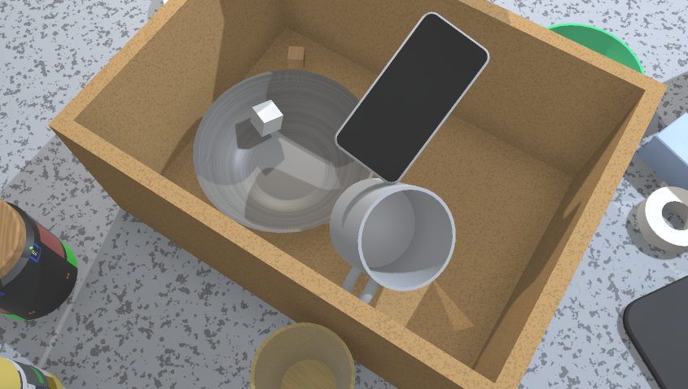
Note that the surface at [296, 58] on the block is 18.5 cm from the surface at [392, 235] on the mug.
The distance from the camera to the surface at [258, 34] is 51.7 cm.
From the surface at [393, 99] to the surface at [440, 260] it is 11.3 cm.
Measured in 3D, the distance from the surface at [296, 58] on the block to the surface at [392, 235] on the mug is 18.5 cm.
